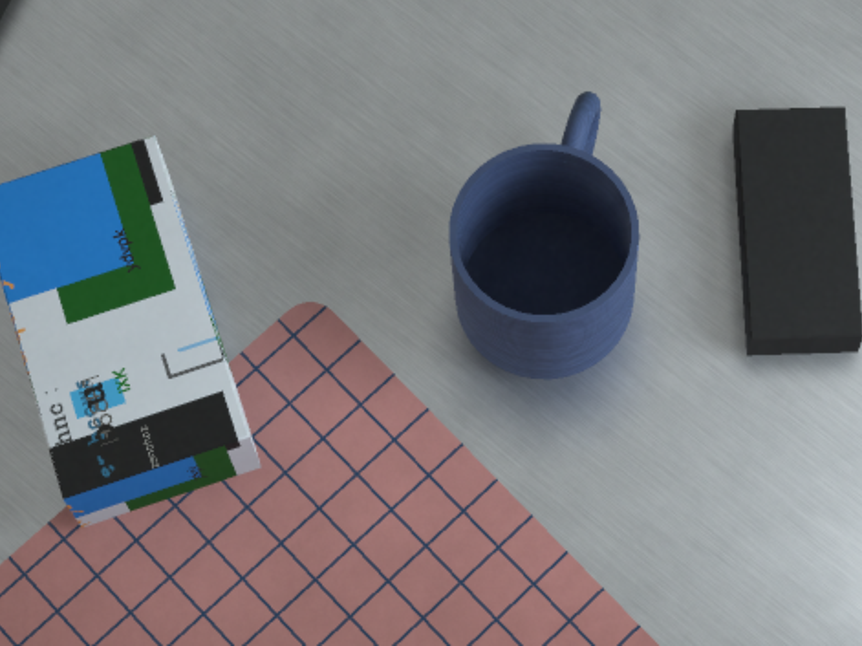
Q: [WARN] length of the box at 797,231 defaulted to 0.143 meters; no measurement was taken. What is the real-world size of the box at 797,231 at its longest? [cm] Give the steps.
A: Distance from the camera ~ 112.0 cm
Edge pixels: (790, 109), (805, 352)
Size in pixels = sqrt((805 - 790)**2 + (352 - 109)**2) = 243 px
Focal length ~ 2690 px
Physical size = distance from the camera * size in pixels / focal length = 112.0 * 243 / 2690 = 10.1 cm
